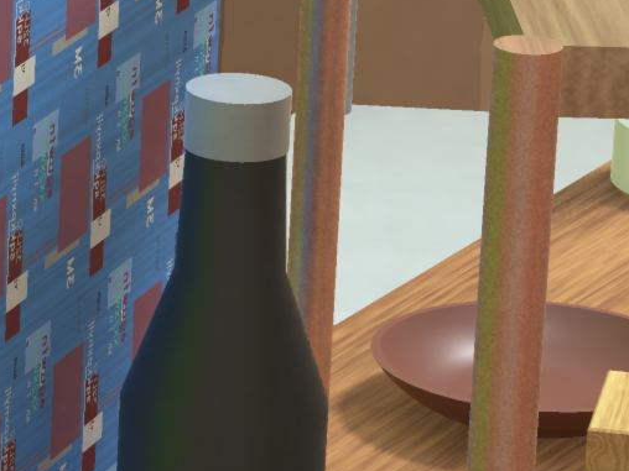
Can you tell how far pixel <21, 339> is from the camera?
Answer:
5.1 feet
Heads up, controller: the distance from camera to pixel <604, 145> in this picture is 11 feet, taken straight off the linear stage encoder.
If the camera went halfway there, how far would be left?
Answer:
5.5 feet
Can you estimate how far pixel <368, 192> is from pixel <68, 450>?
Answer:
5.5 feet
